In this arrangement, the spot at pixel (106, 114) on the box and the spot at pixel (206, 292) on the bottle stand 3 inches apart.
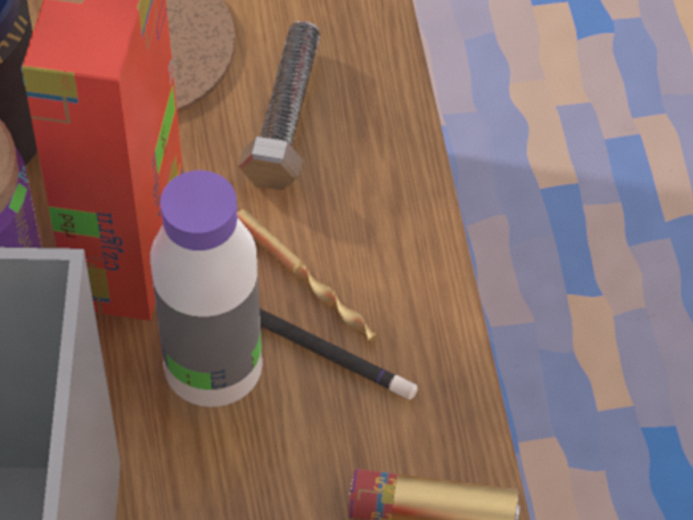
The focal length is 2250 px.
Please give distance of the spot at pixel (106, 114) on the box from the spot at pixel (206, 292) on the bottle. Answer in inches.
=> 3
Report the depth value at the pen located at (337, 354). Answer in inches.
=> 35
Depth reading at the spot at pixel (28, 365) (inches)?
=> 32
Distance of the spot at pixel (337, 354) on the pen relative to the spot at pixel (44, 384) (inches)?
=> 5
